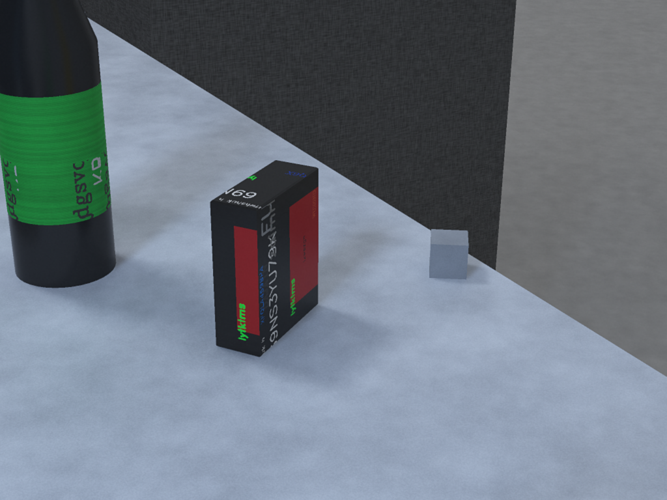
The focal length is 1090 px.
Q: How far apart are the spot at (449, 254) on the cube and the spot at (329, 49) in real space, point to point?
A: 95.9 cm
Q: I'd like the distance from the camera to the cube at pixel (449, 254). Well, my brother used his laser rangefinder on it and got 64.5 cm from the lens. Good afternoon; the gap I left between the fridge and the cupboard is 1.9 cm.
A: 64.5 cm
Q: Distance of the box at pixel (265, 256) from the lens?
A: 54.8 cm
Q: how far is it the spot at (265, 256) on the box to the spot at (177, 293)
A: 10.2 cm
